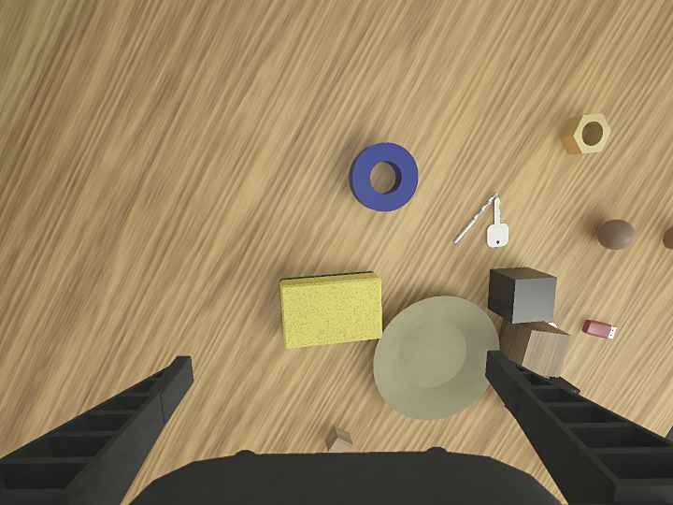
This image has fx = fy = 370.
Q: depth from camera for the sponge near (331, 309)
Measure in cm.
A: 37 centimetres
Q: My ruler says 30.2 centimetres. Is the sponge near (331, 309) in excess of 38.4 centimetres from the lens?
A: nope
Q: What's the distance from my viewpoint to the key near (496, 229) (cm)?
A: 33.6 centimetres
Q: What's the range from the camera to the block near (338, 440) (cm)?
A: 33.5 centimetres
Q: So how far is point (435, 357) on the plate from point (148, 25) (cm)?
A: 35.4 centimetres
